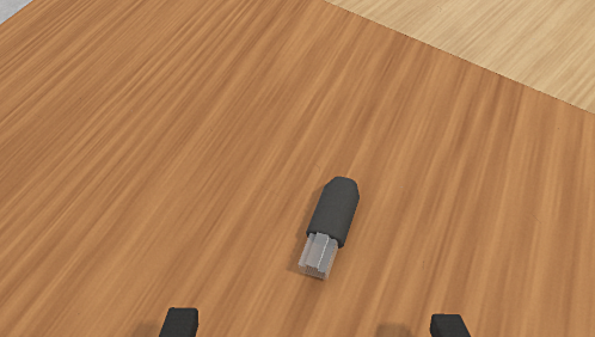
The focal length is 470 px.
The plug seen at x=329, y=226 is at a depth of 19.3 cm.
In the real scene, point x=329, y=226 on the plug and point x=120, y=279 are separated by 9.4 cm, point to point.
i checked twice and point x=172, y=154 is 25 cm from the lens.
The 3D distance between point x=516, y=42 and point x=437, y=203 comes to 12.3 cm.
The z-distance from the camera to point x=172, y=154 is 25 cm.
